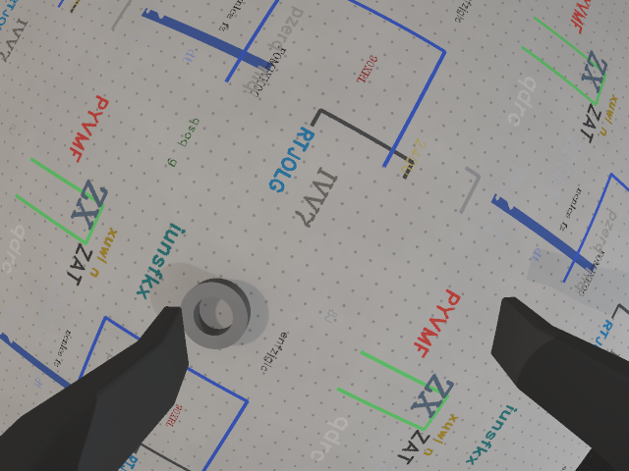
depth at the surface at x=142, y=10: 320 millimeters
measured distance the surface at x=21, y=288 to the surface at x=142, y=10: 286 millimeters
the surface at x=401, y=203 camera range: 337 millimeters
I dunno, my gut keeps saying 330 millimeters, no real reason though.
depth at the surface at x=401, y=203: 337 millimeters
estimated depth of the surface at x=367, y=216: 337 millimeters
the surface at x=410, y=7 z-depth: 325 millimeters
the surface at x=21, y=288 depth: 336 millimeters
